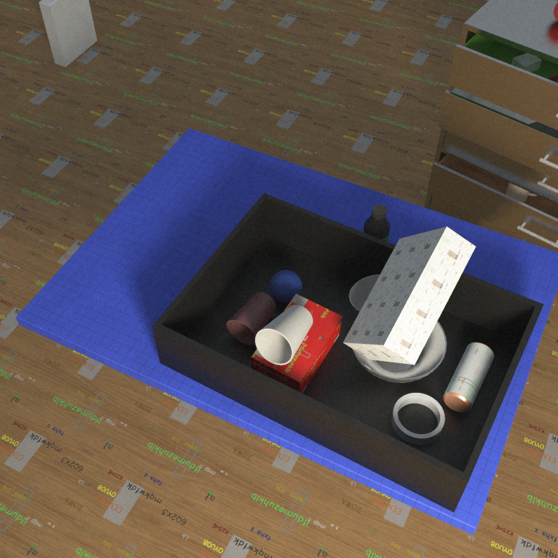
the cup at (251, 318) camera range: 1.4m
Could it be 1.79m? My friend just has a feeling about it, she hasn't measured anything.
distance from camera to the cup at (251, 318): 1.4m
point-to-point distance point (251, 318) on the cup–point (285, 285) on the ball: 0.11m
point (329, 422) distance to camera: 1.23m
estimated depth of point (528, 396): 2.22m
